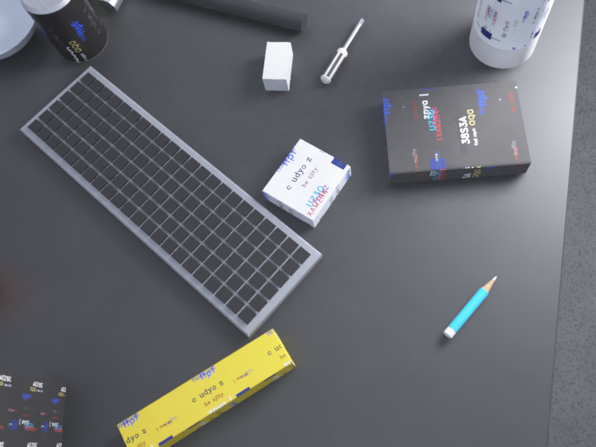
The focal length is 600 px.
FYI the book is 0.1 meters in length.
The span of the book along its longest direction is 0.1 meters.
